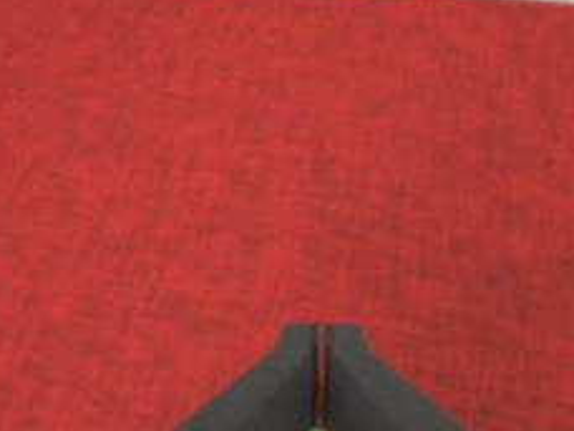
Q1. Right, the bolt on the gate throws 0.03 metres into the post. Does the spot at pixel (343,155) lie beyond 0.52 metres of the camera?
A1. No

